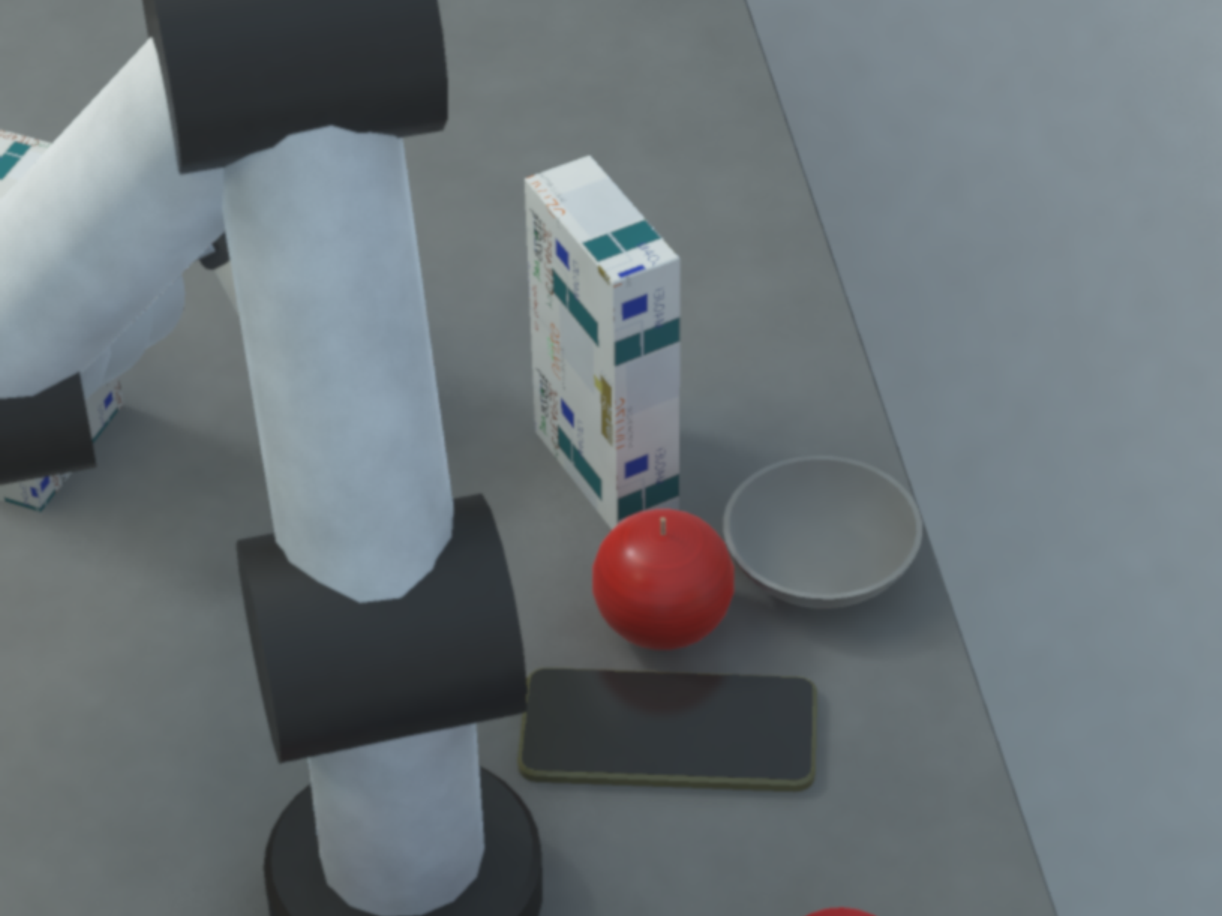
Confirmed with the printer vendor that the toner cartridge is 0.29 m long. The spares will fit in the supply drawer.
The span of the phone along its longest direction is 0.14 m.
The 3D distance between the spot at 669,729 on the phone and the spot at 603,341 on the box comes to 0.19 m.
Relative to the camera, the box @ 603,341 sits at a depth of 1.57 m.
